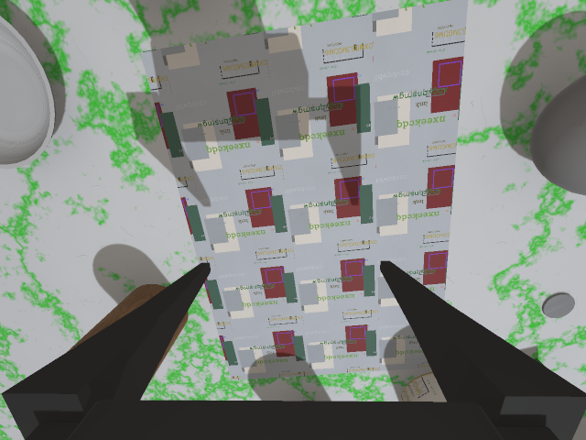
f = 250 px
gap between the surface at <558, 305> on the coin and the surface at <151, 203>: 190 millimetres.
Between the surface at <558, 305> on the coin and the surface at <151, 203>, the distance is 190 millimetres.
